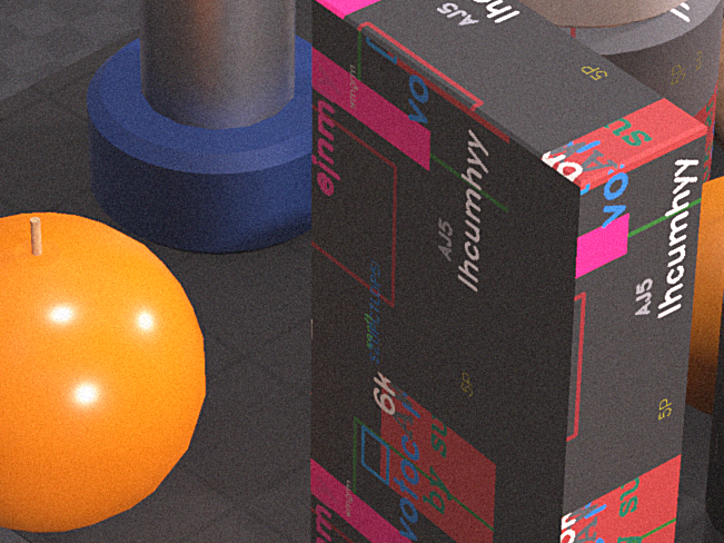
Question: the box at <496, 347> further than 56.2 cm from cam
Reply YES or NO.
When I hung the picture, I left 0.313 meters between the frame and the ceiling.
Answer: YES

